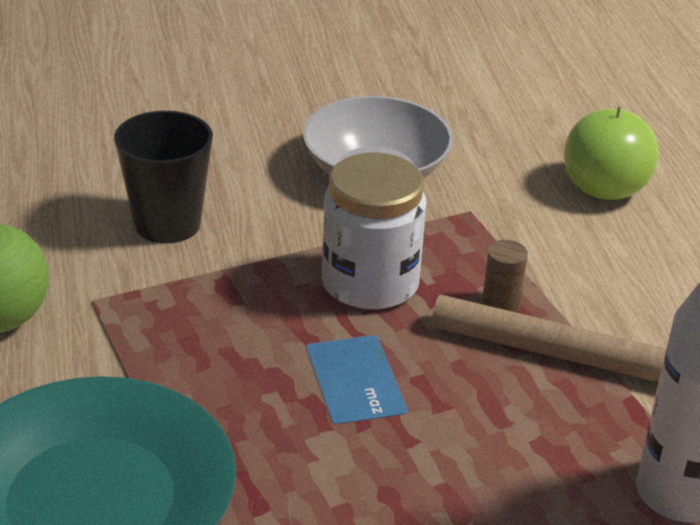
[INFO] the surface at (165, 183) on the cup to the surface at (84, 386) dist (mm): 196
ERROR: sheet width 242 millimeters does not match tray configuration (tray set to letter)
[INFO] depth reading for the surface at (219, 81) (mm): 1339
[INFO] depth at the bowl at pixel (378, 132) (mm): 1253
